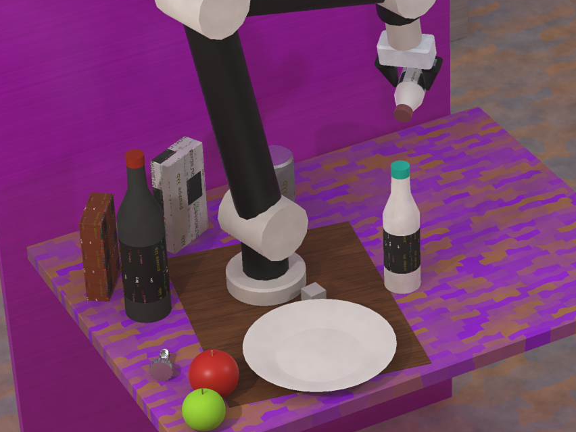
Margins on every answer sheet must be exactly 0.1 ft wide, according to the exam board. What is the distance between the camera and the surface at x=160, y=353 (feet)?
12.8 ft
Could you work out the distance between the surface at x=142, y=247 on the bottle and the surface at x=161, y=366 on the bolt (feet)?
0.7 ft
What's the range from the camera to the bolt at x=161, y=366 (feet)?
12.7 ft
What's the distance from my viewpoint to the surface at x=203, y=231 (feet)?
13.8 ft
